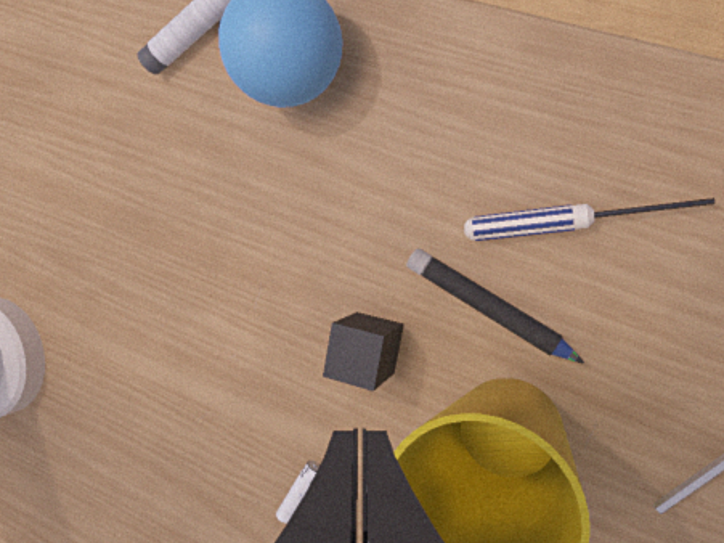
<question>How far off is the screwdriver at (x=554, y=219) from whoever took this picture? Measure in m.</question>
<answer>0.327 m</answer>
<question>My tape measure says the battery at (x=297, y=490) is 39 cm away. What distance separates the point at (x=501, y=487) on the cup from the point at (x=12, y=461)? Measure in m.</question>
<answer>0.375 m</answer>
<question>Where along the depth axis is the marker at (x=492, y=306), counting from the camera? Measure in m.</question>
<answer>0.338 m</answer>
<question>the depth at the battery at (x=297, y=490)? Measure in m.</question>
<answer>0.39 m</answer>
